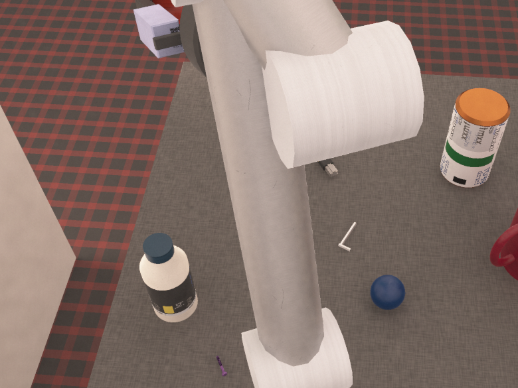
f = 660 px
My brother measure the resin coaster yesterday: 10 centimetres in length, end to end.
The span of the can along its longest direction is 13 centimetres.
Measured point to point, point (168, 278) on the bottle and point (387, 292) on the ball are 24 centimetres apart.
